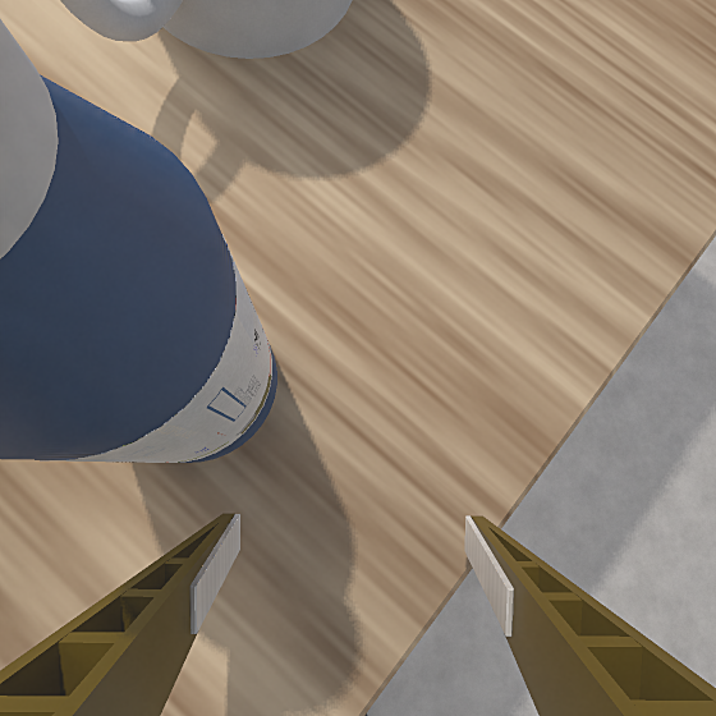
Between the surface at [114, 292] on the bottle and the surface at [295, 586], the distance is 10.4 cm.
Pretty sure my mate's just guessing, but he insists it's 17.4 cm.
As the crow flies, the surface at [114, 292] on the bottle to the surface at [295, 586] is 10.4 cm.
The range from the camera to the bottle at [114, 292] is 4.6 cm.
